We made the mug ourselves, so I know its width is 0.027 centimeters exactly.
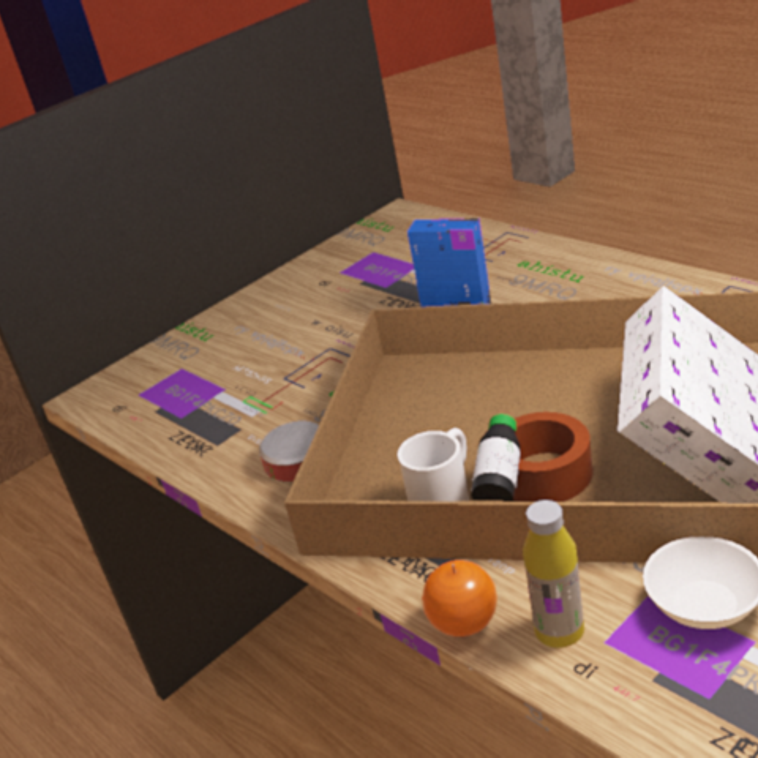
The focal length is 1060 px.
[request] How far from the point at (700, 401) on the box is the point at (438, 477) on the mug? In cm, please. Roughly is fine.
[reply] approx. 28 centimeters
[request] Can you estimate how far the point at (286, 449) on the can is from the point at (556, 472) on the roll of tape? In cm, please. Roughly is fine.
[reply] approx. 33 centimeters
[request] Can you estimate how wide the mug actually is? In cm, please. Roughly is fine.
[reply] About 7 centimeters, going by the photo. Is 0.027 centimeters a typo?
